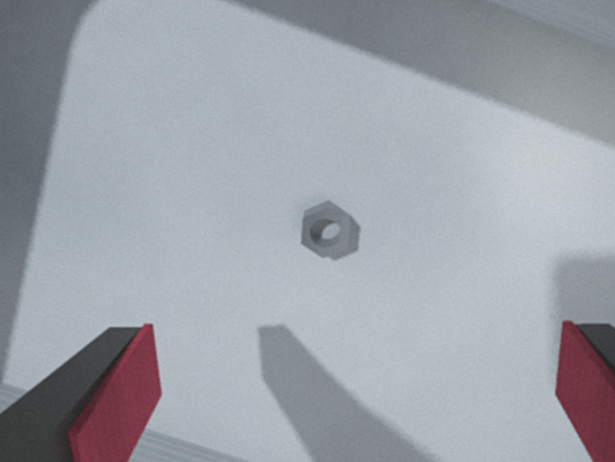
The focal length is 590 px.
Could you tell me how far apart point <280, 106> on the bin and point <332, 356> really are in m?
approx. 0.08 m
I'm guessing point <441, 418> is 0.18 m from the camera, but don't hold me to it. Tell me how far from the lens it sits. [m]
approx. 0.19 m
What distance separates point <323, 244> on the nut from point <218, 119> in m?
approx. 0.04 m
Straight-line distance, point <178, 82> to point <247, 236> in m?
approx. 0.05 m
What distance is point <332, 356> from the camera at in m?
approx. 0.18 m
